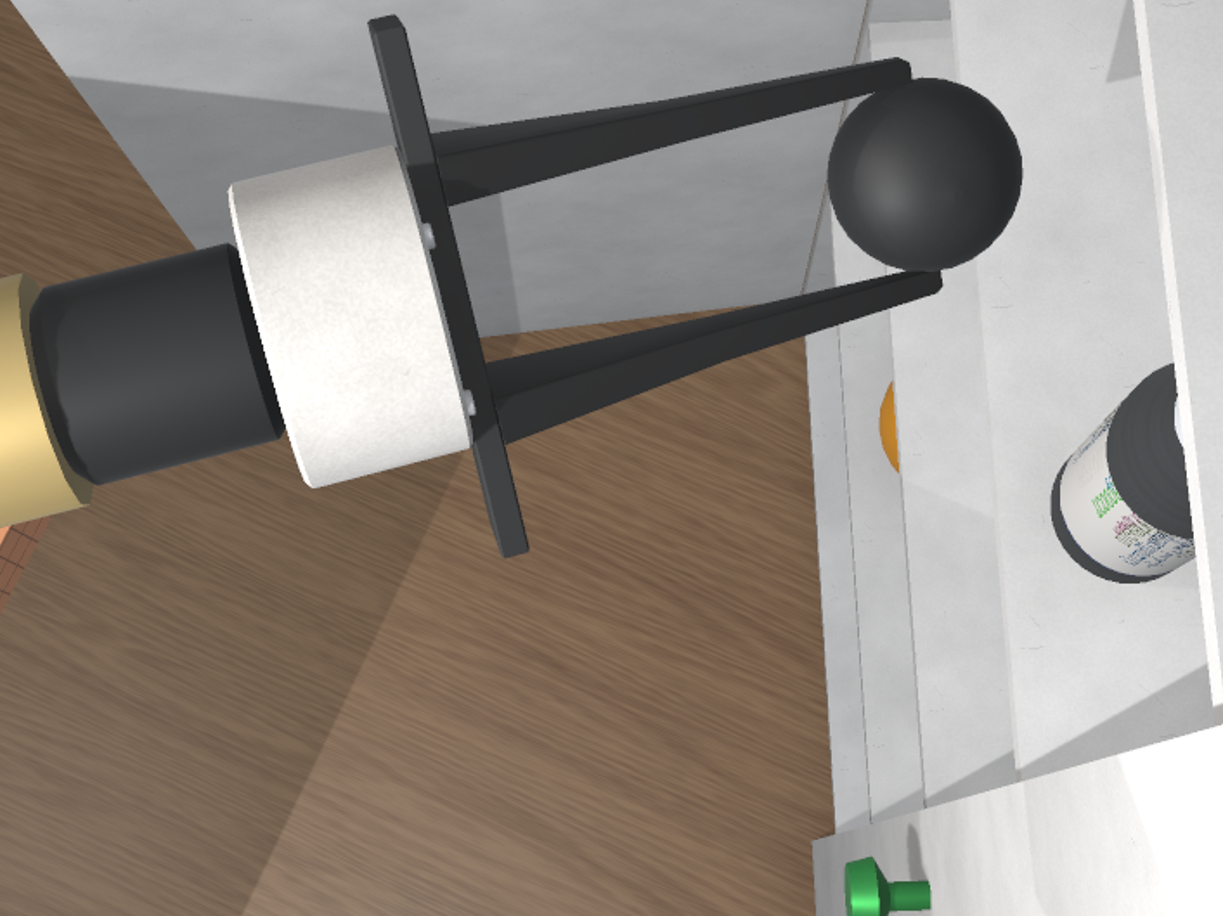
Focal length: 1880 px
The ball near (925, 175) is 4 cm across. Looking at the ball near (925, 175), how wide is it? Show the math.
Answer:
Physical size ≈ 4.0 cm, as given
There's nothing to calculate: the width is 4.0 cm.
